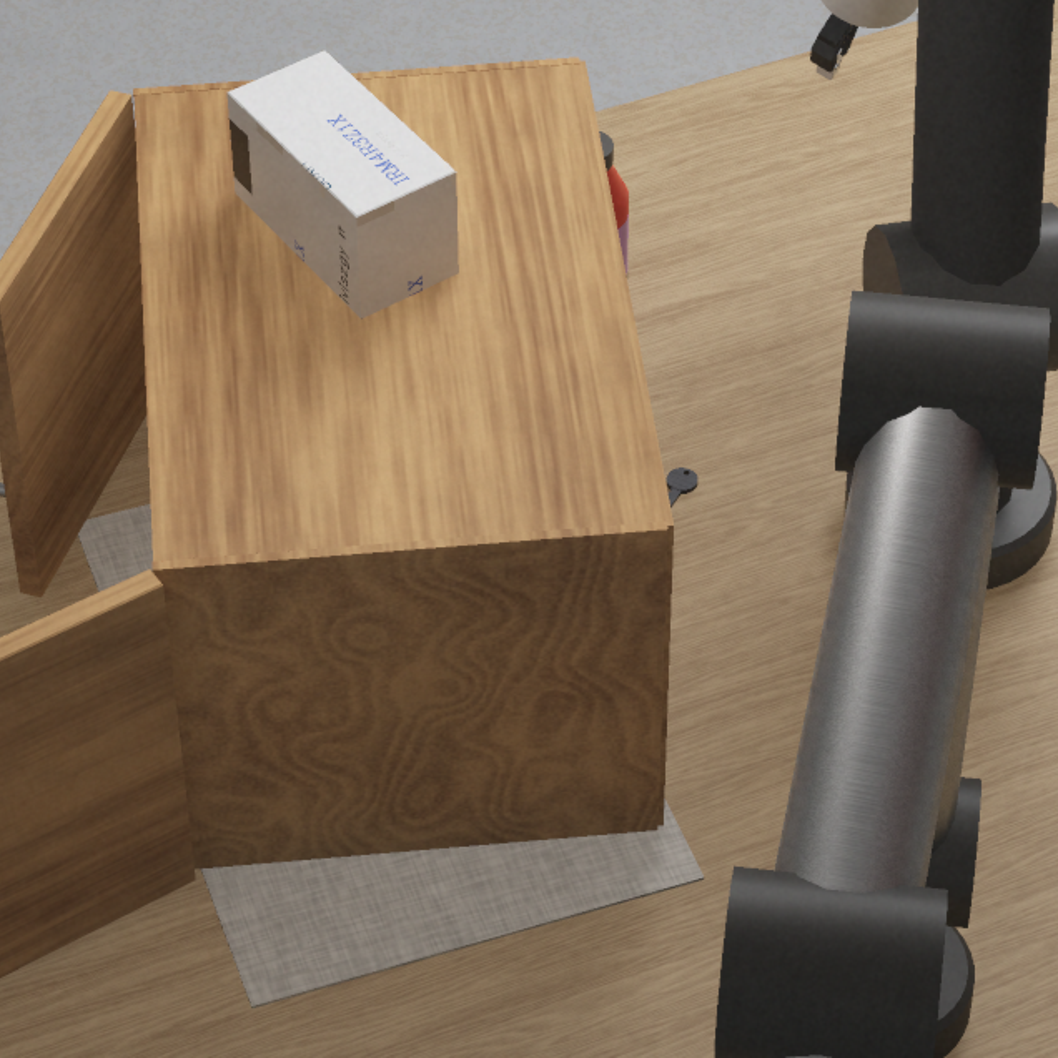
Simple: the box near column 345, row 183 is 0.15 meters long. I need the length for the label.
0.15 meters
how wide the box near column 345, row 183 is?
0.09 meters
